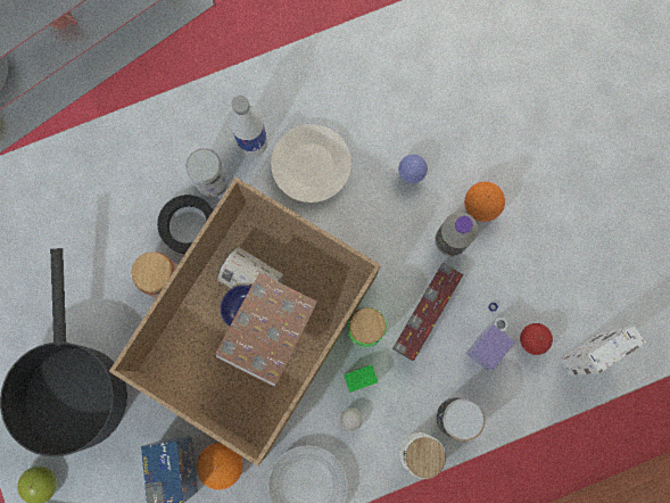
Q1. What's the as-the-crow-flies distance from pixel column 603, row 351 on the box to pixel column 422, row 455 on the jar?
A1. 0.36 metres

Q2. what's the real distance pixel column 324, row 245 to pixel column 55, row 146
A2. 0.58 metres

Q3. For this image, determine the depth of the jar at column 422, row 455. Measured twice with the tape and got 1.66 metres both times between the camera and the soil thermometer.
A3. 1.46 metres

